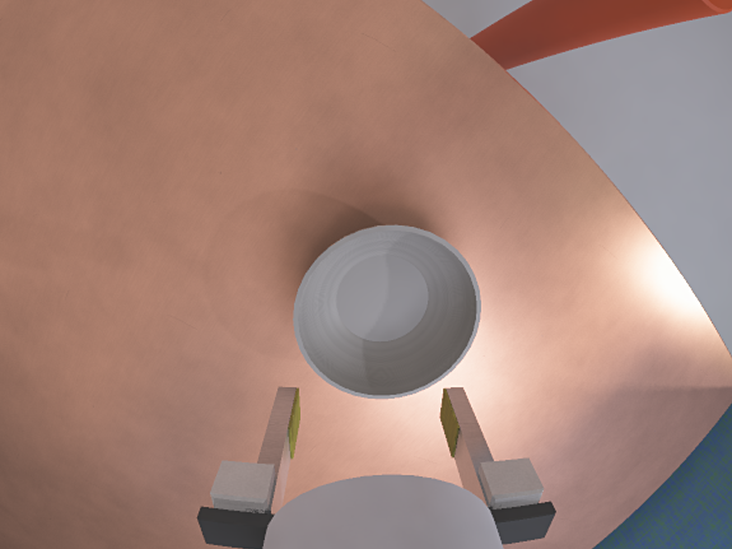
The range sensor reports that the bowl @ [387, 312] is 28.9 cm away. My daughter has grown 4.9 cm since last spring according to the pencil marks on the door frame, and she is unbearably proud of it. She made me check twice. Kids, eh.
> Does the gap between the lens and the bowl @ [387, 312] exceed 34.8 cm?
no
